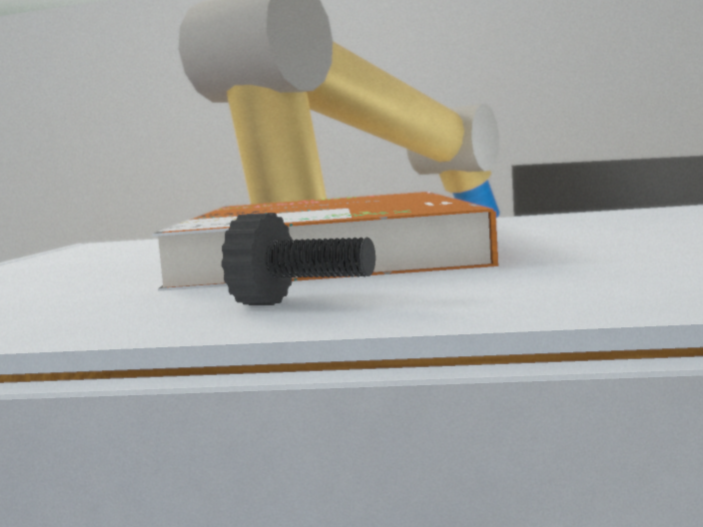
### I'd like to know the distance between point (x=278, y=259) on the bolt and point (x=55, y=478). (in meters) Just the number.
0.085

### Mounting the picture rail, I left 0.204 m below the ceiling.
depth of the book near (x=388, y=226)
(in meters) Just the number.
0.276

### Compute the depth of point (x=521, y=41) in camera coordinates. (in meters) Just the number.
3.749

